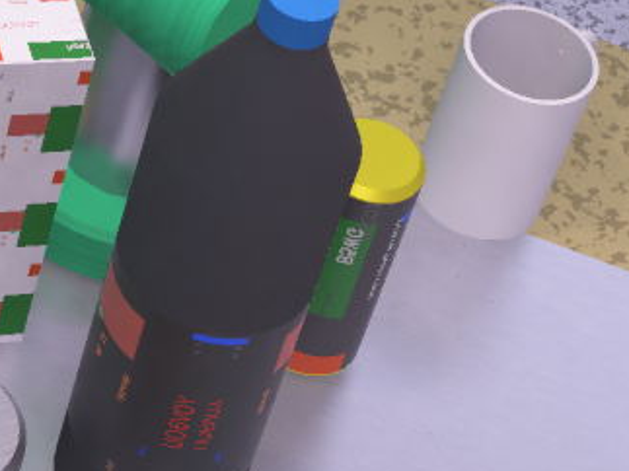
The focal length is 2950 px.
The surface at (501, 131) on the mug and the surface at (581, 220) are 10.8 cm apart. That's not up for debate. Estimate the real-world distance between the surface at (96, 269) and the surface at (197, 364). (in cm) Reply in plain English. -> 20.2 cm
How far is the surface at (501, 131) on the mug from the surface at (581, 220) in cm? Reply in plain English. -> It comes to 10.8 cm.
